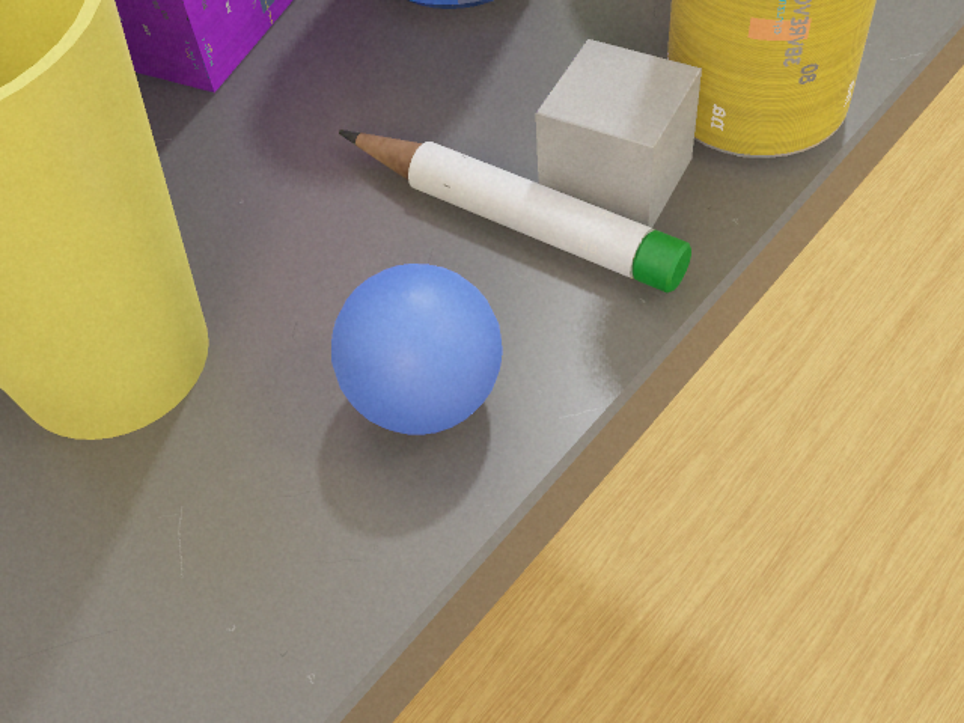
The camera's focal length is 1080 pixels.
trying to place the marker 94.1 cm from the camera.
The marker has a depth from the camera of 28.7 cm.
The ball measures 3.8 cm across.
